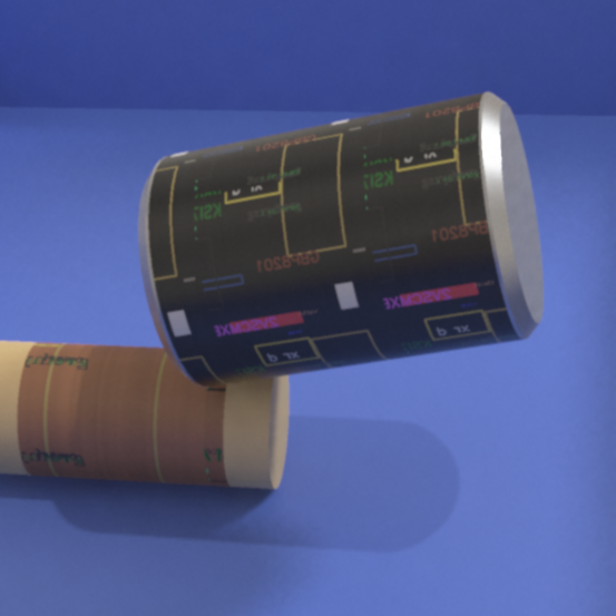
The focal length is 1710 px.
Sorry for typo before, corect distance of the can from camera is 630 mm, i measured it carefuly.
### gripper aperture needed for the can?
92 mm.

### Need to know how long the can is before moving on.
159 mm.

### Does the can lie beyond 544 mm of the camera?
Yes.

